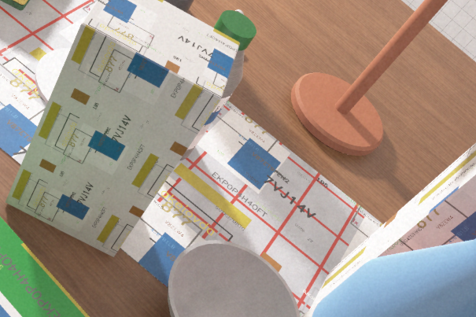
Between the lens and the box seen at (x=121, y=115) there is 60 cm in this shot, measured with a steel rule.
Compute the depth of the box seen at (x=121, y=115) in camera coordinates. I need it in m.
0.6 meters.
